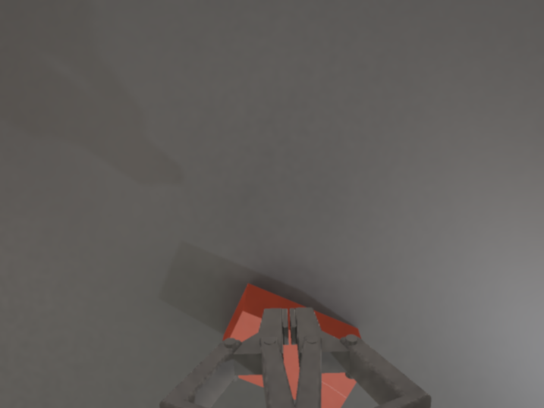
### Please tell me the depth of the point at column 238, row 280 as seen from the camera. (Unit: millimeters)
roughly 228 mm

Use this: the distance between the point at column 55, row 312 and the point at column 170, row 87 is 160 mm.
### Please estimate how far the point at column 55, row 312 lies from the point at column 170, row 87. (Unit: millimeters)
160 mm

